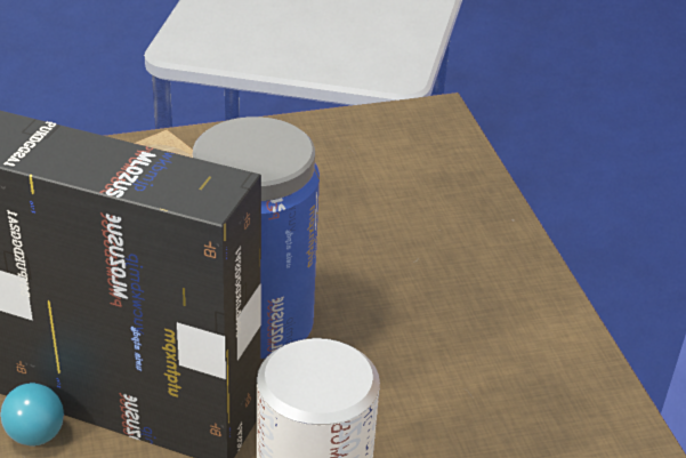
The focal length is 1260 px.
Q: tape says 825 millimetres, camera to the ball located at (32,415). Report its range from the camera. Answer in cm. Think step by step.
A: Distance ~ 82.5 cm (as stated)
So the depth is 82.5 cm.
